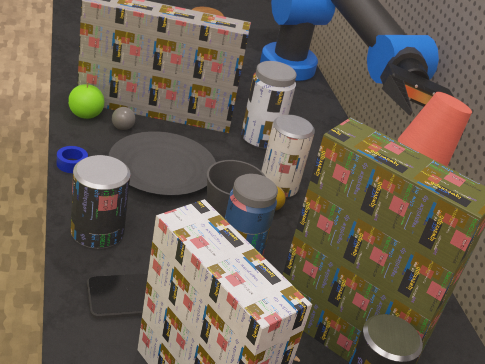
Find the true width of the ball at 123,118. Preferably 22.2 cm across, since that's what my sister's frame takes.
3.9 cm
